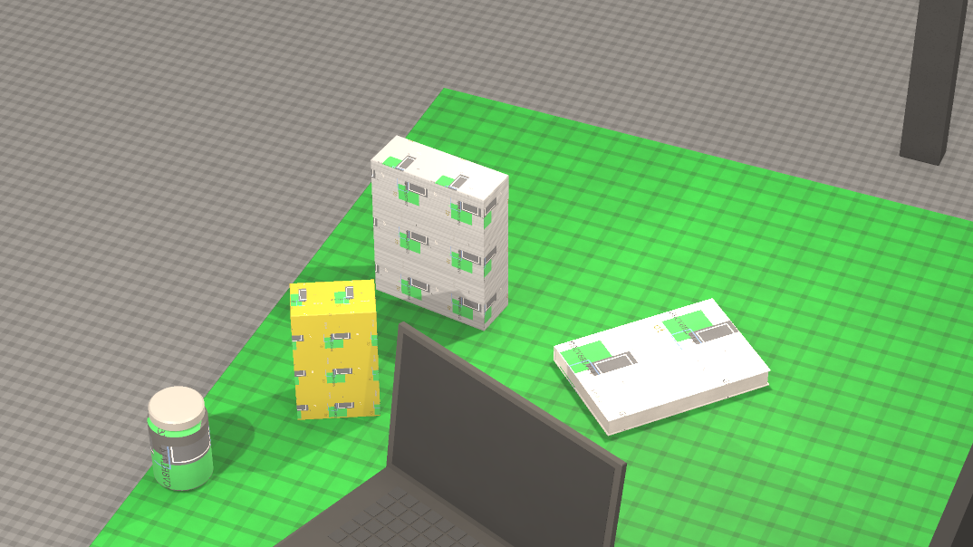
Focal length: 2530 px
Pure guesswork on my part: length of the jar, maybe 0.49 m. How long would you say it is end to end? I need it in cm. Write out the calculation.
Distance ≈ 289.9 cm
Edges: (173, 387), (186, 490)
Size in the image = sqrt((186 - 173)^2 + (490 - 387)^2) = 104 px
Physical size = distance * size in the image / focal length = 289.9 * 104 / 2530 = 11.9 cm
